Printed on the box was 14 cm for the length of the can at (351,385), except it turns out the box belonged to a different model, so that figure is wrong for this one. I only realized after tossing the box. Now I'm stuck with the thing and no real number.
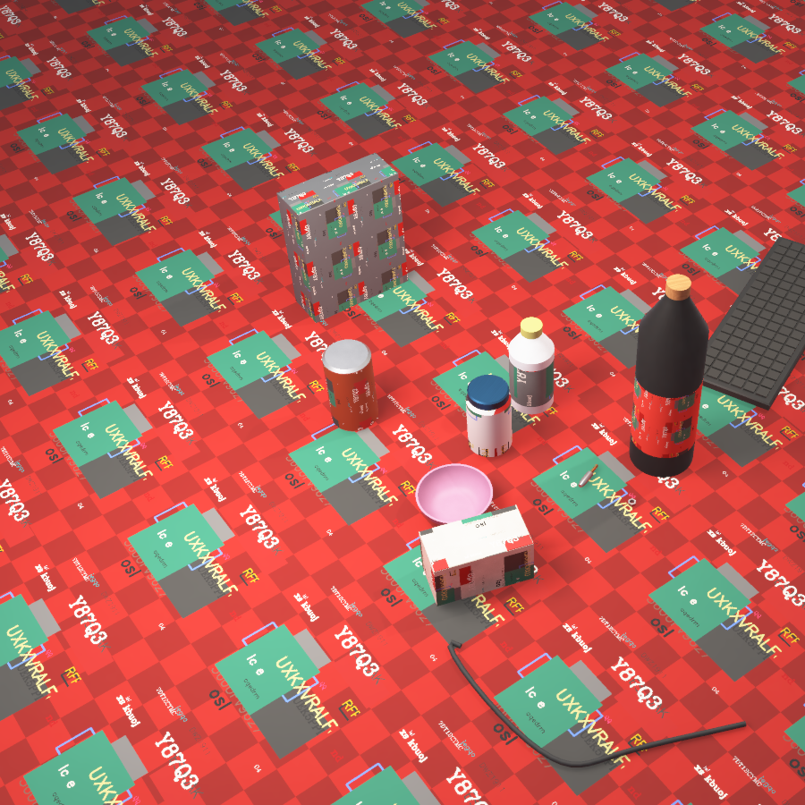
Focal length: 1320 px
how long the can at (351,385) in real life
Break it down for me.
Depth ~ 180.2 cm
Opposite edges: (343, 339), (358, 430)
Apparent span = sqrt((358 - 343)**2 + (430 - 339)**2) = 92 px
True span = depth * apparent span / focal length = 180.2 * 92 / 1320 = 12.6 cm
